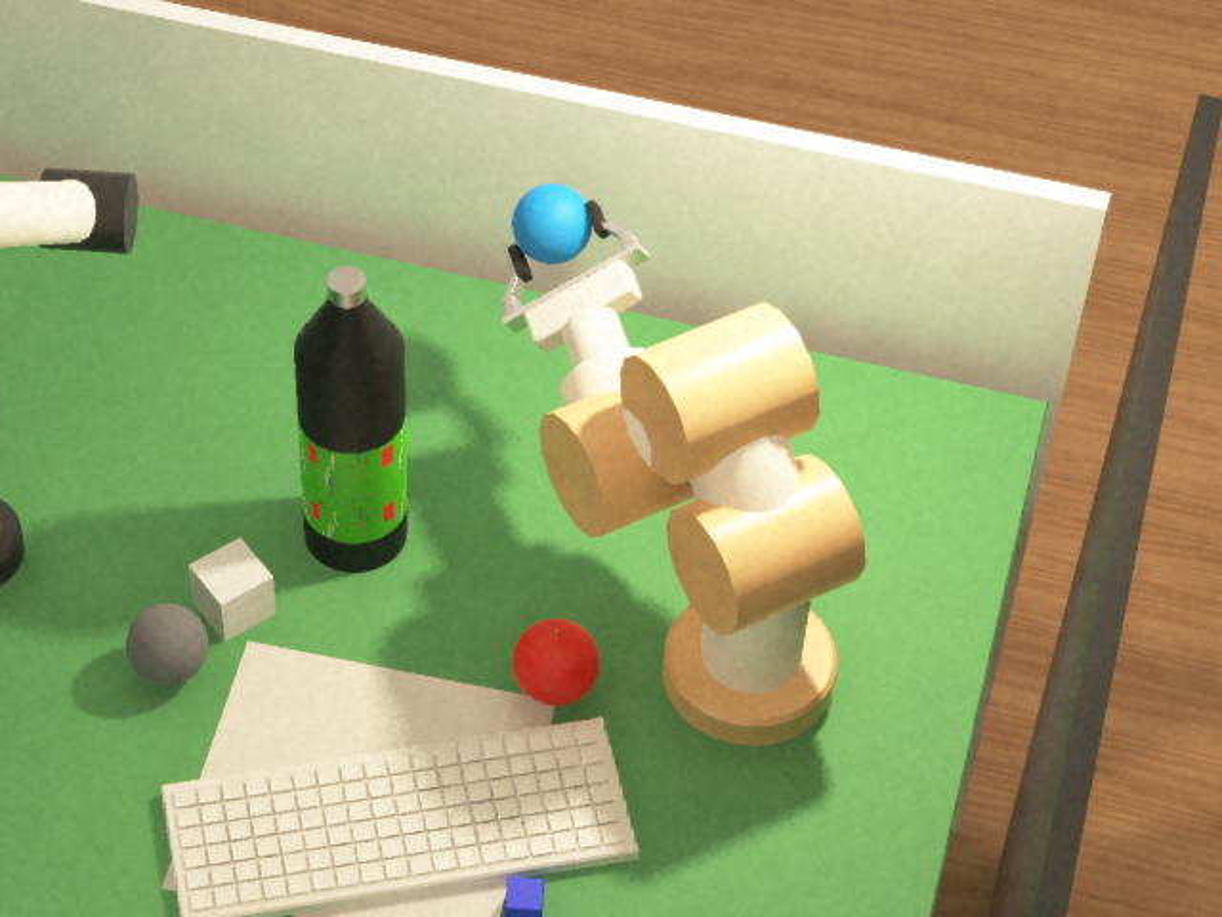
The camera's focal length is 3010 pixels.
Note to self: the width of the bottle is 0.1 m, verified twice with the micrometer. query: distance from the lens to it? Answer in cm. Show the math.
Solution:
Real size = 10.0 cm (as stated)
Edge pixels: (298, 420), (405, 417)
Size in the image = √((405 − 298)² + (420 − 417)²) = 107 px
Depth = focal length × real size / size in the image = 3010 × 10.0 / 107 = 281.3 cm
